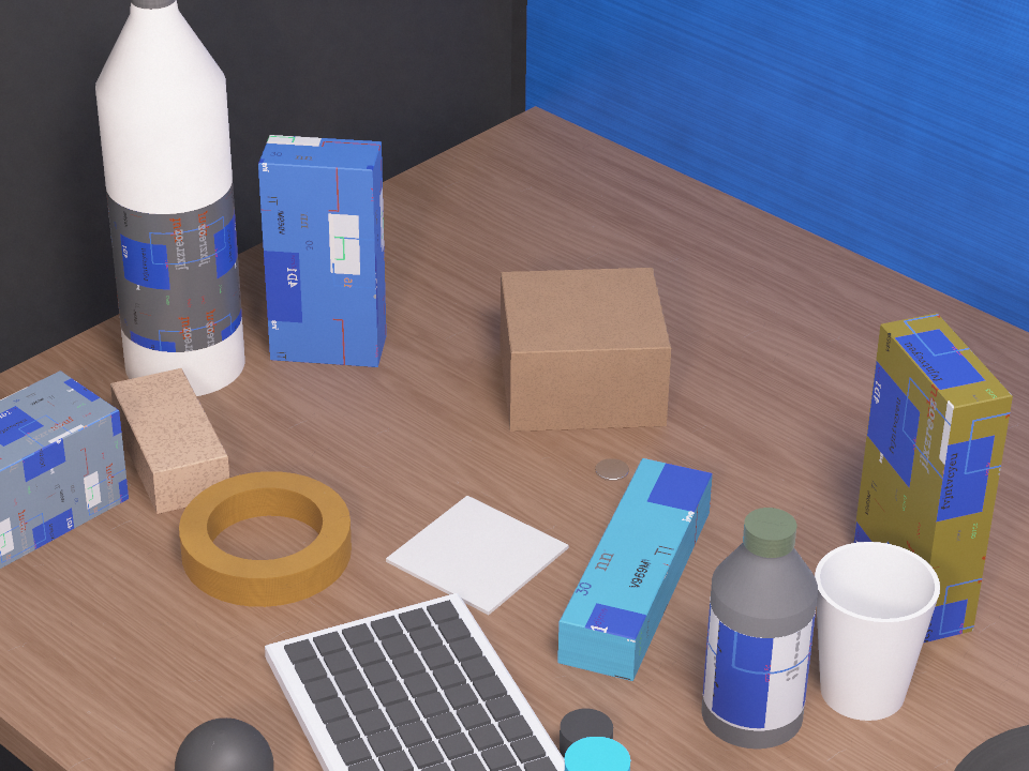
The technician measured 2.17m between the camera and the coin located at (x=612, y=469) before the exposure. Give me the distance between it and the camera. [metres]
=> 2.17m
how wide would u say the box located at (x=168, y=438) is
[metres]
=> ~0.08m
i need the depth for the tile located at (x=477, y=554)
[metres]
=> ~2.06m
